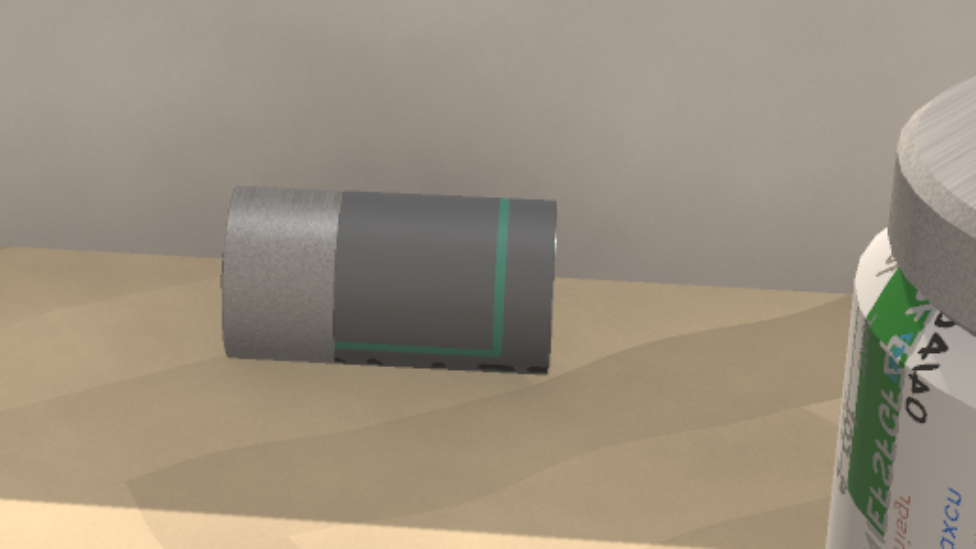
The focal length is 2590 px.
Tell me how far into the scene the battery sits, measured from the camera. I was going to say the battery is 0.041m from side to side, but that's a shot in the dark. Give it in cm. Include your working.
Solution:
Actual span: about 3.2 cm
Opposite edges: (383, 365), (392, 194)
Span in the image = sqrt((392 - 383)^2 + (365 - 194)^2) = 171 px
Depth = focal length * actual span / span in the image = 2590 * 3.2 / 171 = 48.5 cm
